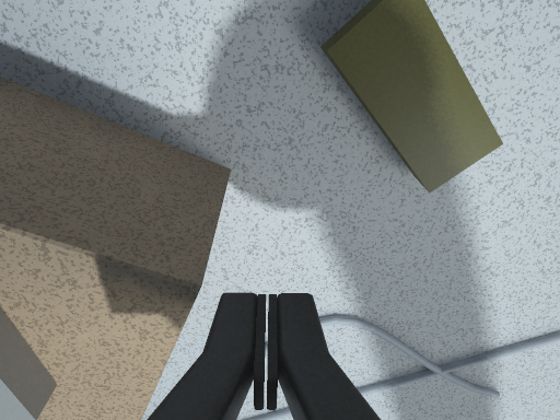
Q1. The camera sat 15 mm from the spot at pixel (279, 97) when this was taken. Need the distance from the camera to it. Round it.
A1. That 15 mm doesn't fit this picture. I'd estimate 15 centimetres.

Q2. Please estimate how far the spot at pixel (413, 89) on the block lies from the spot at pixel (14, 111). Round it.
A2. 15 centimetres.

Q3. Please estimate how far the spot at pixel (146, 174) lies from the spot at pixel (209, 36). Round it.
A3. 6 centimetres.

